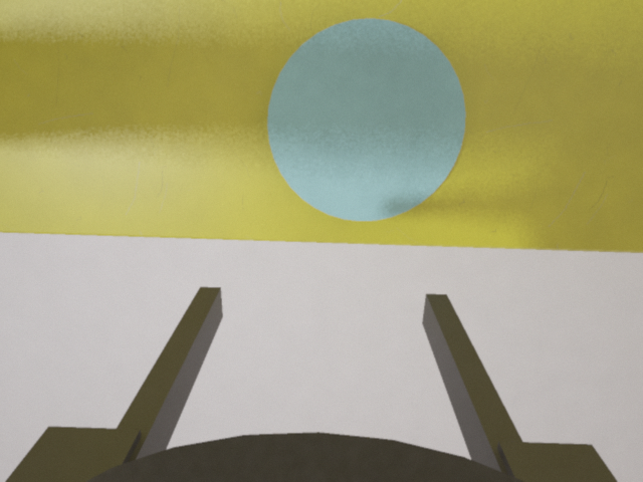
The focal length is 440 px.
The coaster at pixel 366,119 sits 0.2 metres from the camera.
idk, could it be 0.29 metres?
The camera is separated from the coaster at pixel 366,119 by 0.2 metres.
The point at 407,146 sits 0.21 metres from the camera.
